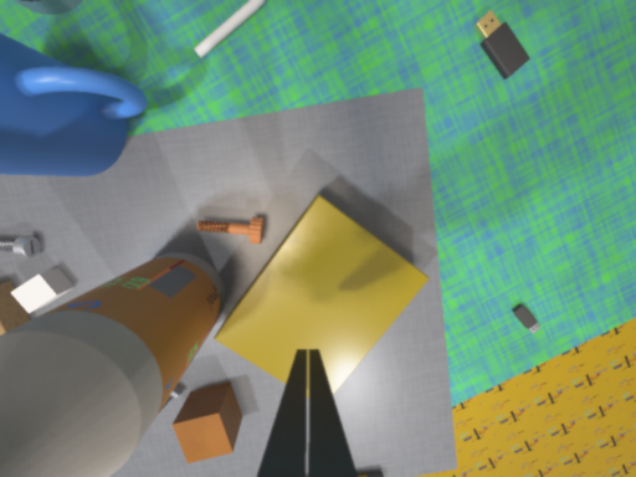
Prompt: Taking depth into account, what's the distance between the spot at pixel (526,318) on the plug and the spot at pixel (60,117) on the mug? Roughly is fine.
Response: About 34 cm

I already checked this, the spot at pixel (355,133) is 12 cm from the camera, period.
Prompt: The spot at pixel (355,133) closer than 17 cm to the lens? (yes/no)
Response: Yes

